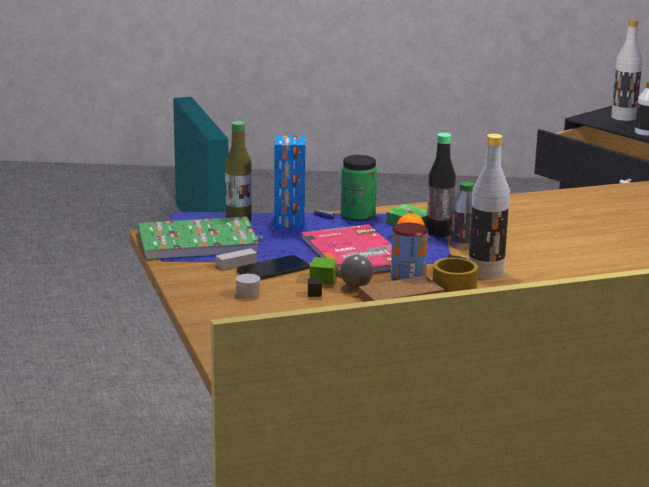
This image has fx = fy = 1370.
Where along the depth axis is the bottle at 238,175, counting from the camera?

3.1 m

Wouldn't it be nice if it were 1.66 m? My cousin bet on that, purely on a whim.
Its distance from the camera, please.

3.1 m

